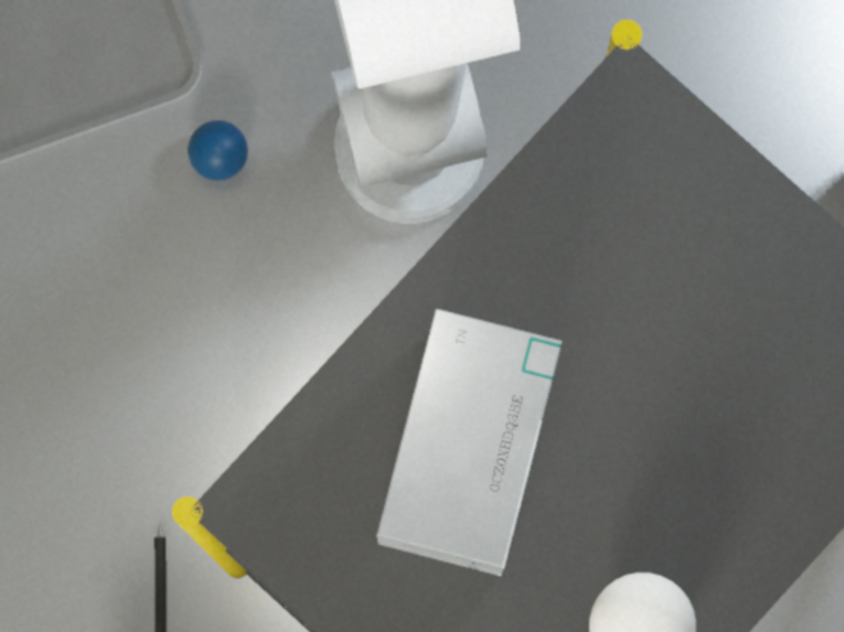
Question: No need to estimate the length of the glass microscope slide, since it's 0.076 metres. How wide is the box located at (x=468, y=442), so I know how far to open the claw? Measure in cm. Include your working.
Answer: Distance ~ 181.2 cm
Endpoints: (405, 425), (530, 458)
Span in pixels = sqrt((530 - 405)**2 + (458 - 425)**2) = 129 px
Focal length ~ 3450 px
Physical span = distance * span in pixels / focal length = 181.2 * 129 / 3450 = 6.8 cm
